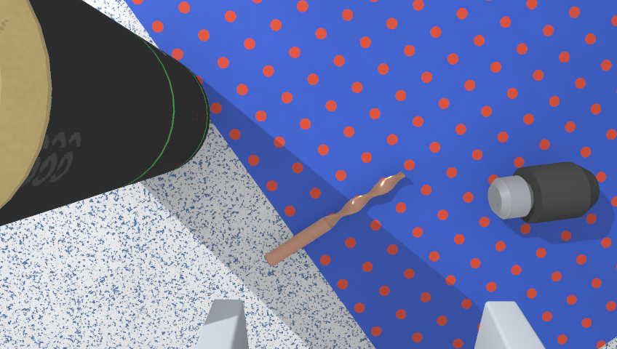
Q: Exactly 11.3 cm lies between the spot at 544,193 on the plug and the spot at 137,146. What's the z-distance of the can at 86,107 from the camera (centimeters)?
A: 5.4
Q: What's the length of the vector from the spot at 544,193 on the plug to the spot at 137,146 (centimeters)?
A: 11.3
